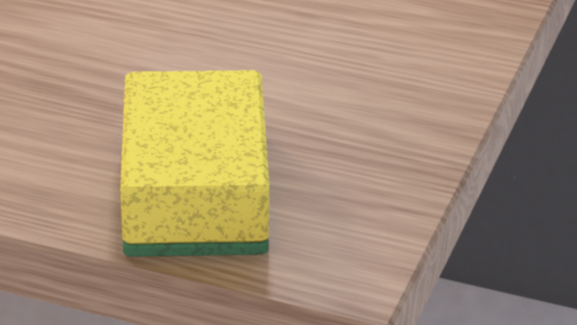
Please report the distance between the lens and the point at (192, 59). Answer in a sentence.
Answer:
The camera is separated from the point at (192, 59) by 0.901 m.
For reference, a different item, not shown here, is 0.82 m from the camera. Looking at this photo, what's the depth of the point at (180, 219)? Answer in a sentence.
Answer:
The distance between the lens and the point at (180, 219) is 0.762 m.
